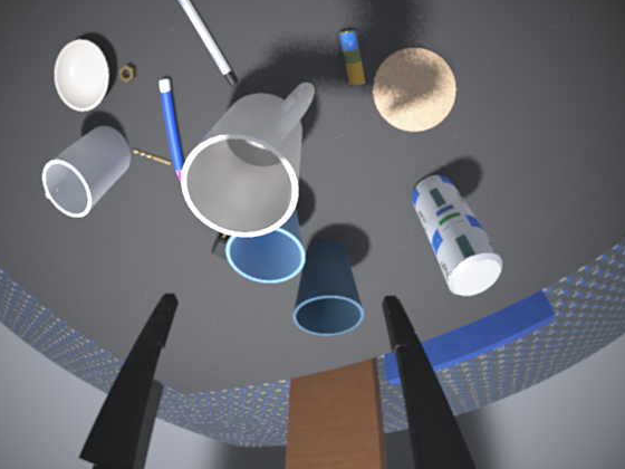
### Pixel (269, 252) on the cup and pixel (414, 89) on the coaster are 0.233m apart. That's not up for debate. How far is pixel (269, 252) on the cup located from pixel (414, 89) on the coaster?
0.233m.

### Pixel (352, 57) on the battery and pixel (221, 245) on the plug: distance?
~0.25m.

